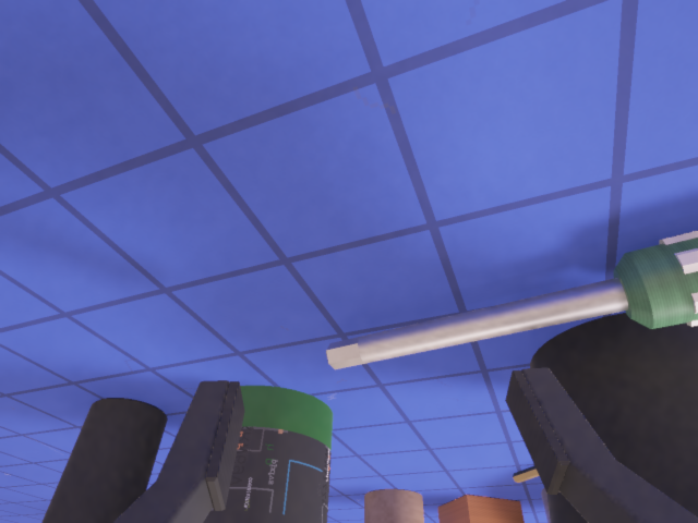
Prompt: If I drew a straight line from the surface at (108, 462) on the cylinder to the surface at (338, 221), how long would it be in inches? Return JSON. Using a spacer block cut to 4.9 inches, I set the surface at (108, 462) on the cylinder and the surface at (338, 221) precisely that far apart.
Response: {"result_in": 4.9}

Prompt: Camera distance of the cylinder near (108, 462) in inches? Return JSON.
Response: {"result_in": 5.9}

